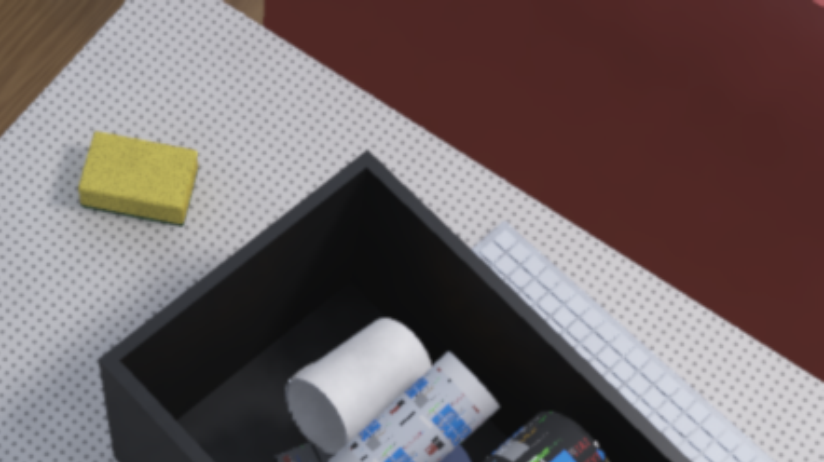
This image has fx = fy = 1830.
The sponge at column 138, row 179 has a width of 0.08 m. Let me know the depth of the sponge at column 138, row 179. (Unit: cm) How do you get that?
Real span ≈ 8.0 cm (as stated)
Endpoints: (130, 217), (145, 140)
Apparent span = √((145 - 130)² + (217 - 140)²) = 78 px
Distance = focal length · real span / apparent span = 1830 · 8.0 / 78 = 187.7 cm
